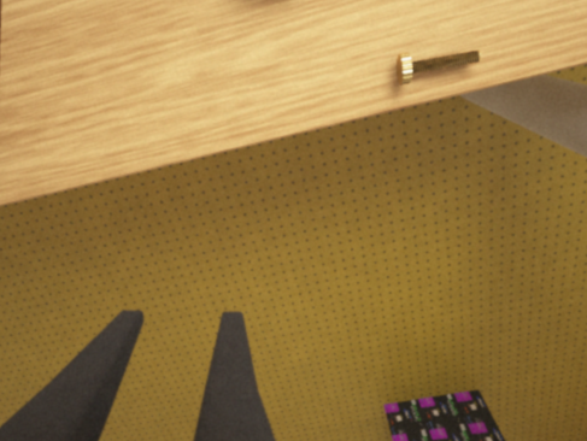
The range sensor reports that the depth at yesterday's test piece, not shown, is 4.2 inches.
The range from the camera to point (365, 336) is 53.1 inches.
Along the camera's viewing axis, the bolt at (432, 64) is 10.8 inches out.
